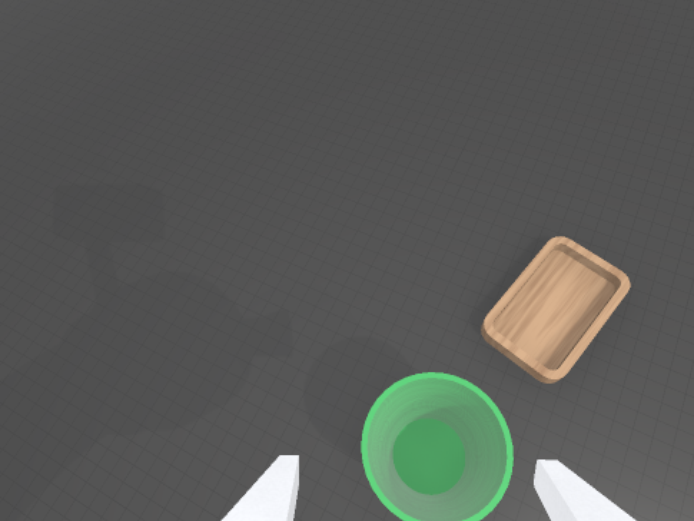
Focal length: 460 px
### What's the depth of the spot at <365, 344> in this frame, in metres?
0.337 metres

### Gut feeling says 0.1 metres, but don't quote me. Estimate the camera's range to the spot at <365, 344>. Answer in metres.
0.337 metres

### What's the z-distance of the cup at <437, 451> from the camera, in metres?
0.295 metres

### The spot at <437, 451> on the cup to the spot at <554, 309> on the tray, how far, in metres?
0.131 metres

